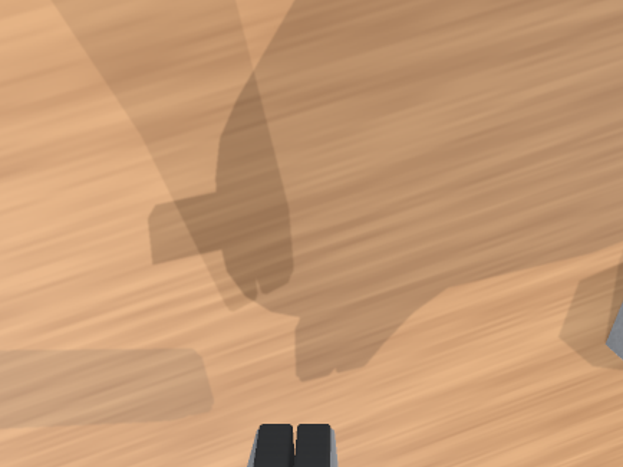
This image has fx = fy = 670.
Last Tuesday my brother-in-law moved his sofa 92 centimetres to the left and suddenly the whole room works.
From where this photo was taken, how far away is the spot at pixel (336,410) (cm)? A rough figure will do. about 15 centimetres
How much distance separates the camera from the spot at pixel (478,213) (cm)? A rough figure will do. about 14 centimetres
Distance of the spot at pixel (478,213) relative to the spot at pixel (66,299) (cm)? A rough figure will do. about 8 centimetres
